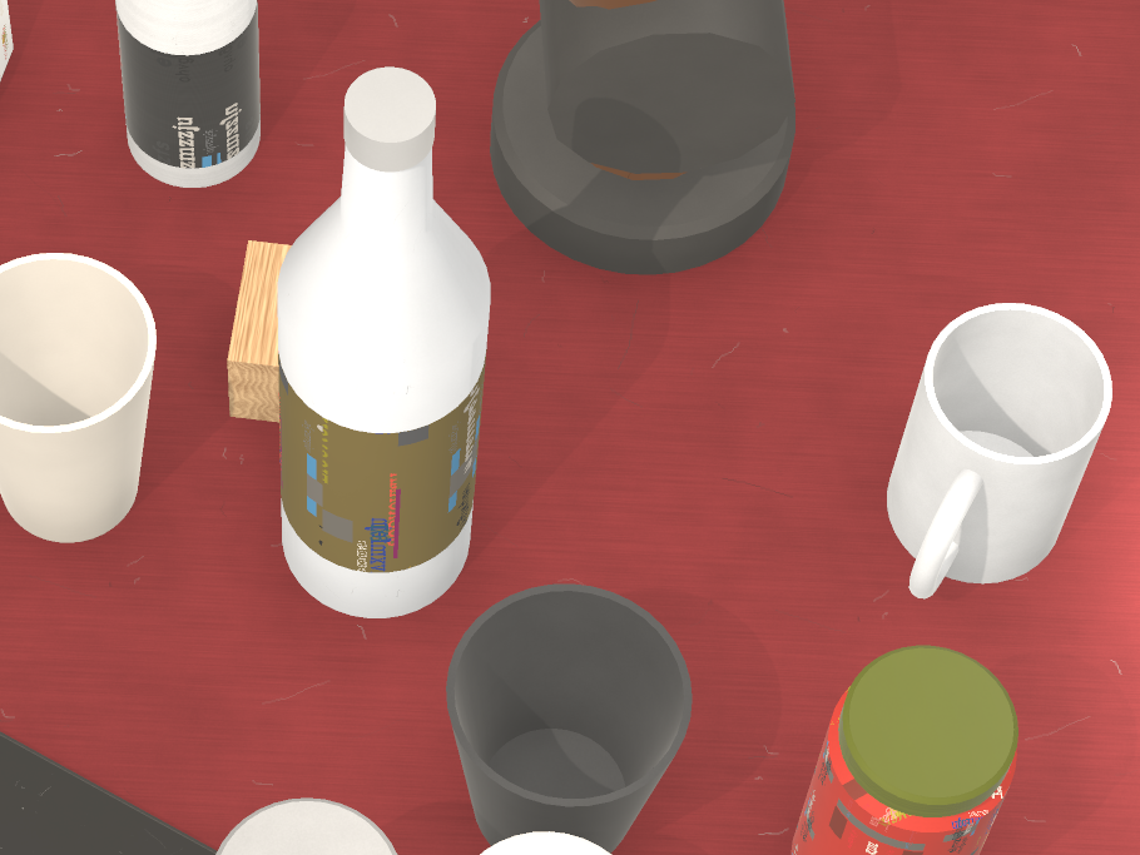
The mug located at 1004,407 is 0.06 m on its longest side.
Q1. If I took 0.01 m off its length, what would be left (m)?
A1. 0.05 m

